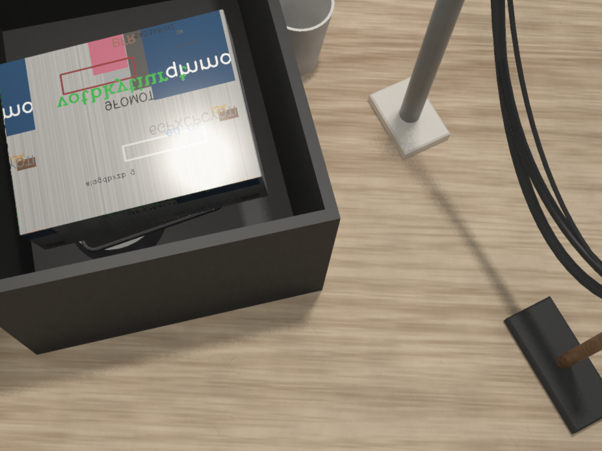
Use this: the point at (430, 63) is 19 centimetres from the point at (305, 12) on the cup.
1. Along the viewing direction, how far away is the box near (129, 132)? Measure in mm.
728 millimetres
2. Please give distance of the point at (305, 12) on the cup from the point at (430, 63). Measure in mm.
190 millimetres
